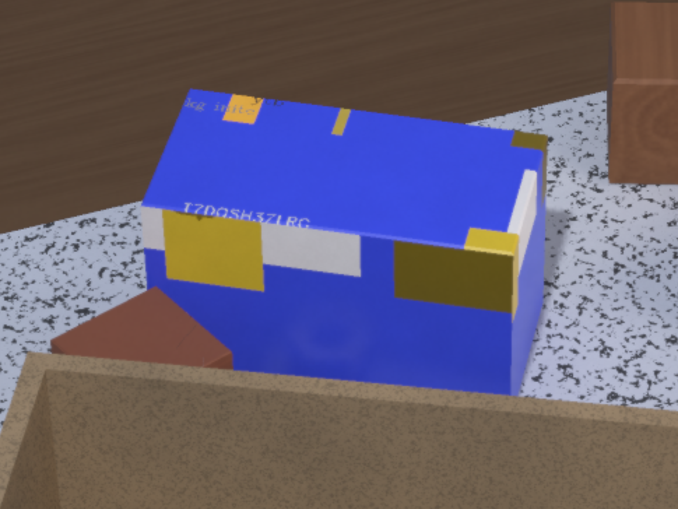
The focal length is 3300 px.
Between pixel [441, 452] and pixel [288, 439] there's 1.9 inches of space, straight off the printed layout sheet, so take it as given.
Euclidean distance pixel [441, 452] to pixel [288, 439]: 1.9 inches
